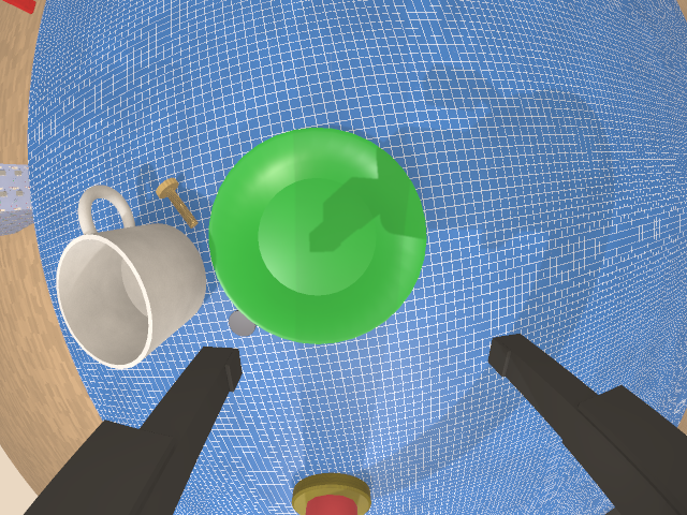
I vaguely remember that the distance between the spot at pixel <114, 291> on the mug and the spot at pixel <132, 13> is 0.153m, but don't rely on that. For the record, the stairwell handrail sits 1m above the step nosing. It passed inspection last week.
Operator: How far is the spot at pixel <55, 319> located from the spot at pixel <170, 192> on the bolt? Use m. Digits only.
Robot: 1.662
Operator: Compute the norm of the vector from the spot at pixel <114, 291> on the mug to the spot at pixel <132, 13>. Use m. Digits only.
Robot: 0.277
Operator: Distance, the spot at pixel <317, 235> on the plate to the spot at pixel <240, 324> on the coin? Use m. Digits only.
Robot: 0.096
